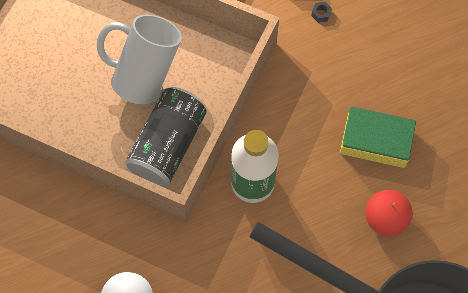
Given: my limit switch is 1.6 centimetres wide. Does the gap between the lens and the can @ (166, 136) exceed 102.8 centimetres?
Yes.
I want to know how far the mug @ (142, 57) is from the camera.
~120.8 centimetres.
